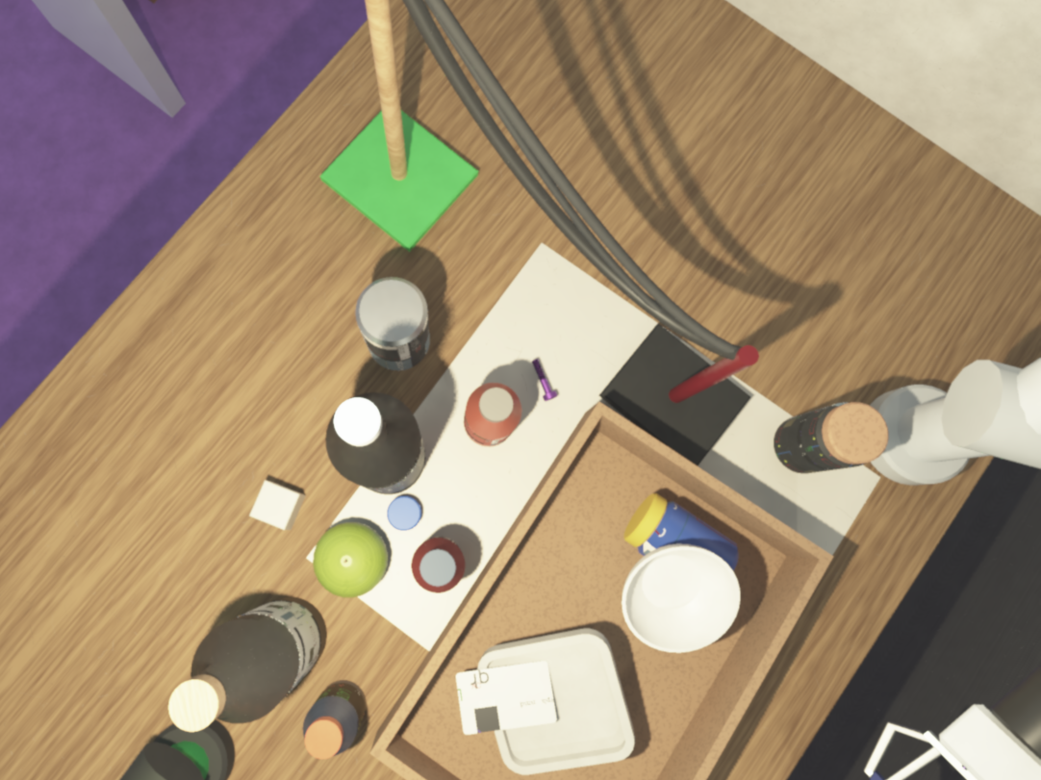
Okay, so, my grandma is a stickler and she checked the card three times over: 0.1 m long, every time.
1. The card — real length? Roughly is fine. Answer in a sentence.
That's given as 0.1 m.
